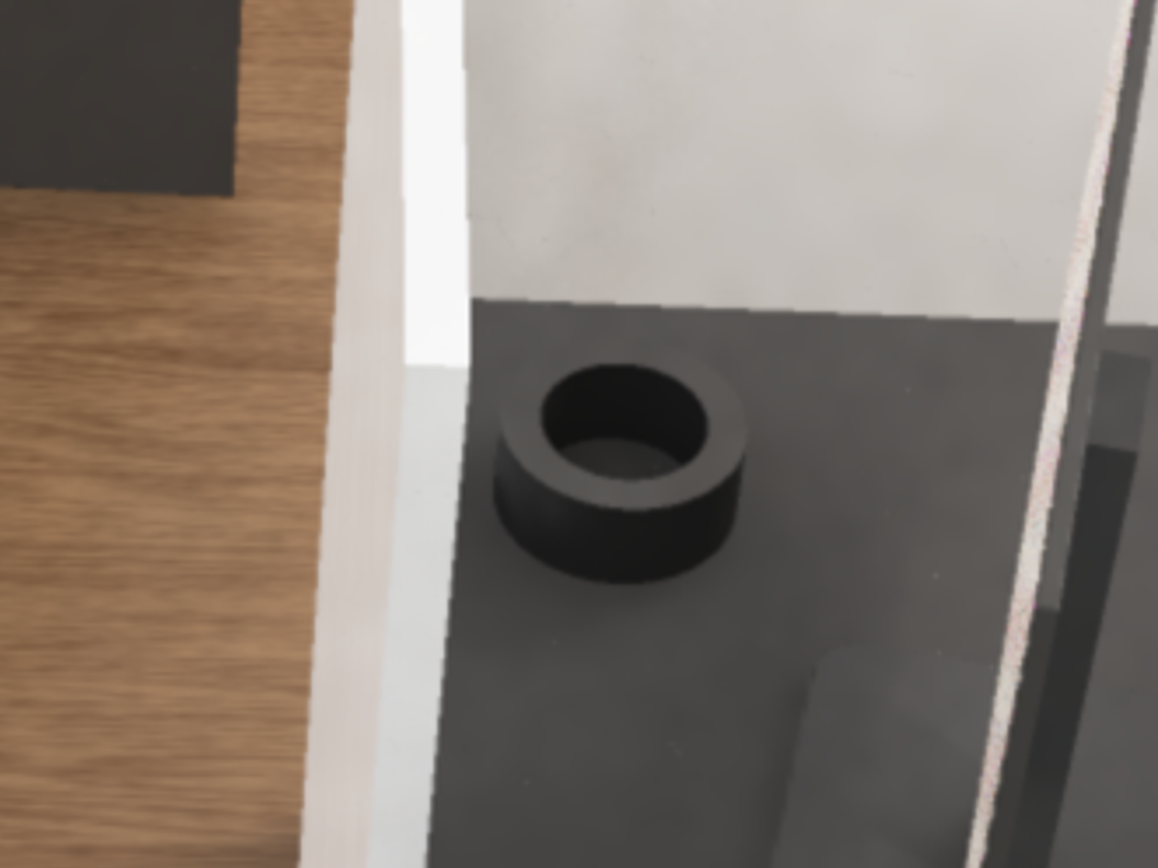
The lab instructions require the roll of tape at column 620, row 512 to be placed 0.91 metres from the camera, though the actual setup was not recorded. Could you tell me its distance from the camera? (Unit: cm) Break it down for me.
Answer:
True size ≈ 10.7 cm
Edge pixels: (499, 443), (738, 477)
Size in pixels = √((738 - 499)² + (477 - 443)²) = 241 px
Focal length ≈ 5020 px
Depth = focal length × true size / size in pixels = 5020 × 10.7 / 241 = 222.9 cm
